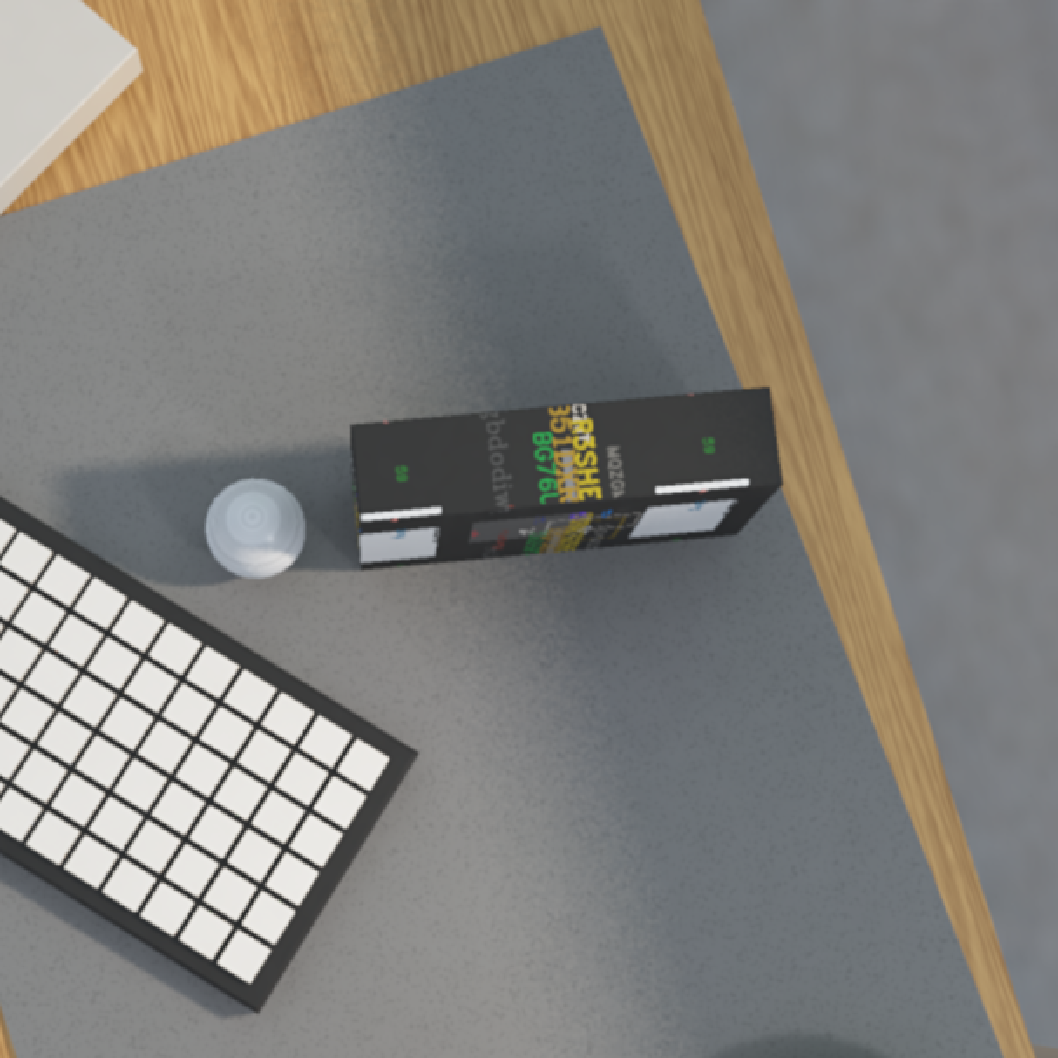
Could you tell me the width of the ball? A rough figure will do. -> About 4 cm.
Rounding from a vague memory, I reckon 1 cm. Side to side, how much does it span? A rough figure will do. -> About 4 cm.
